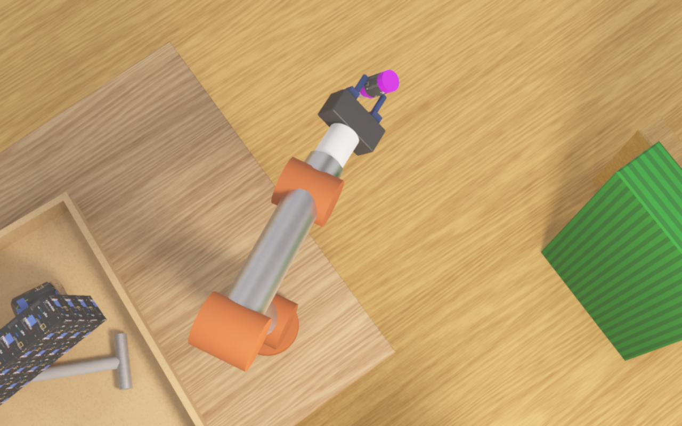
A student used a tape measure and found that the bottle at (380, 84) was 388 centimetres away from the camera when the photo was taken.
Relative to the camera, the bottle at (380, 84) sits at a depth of 388 centimetres.
